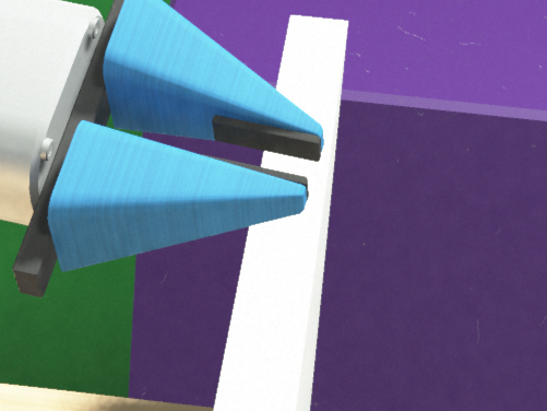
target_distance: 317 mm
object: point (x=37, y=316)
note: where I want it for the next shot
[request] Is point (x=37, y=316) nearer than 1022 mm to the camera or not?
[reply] no
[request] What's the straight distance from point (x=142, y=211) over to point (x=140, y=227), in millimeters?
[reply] roughly 7 mm
